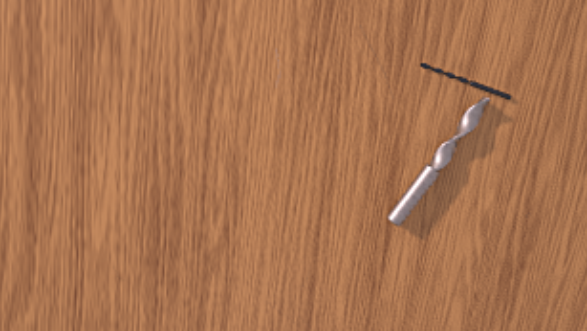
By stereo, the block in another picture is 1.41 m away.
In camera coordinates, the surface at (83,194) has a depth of 0.303 m.
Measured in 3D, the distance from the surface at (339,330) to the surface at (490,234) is 0.12 m.
